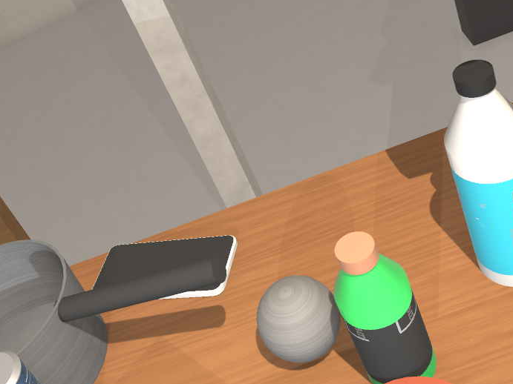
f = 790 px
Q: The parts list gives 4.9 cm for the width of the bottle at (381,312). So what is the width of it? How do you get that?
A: Actual size: about 4.9 cm (your figure)
No estimate is needed, so the answer is 4.9 cm.
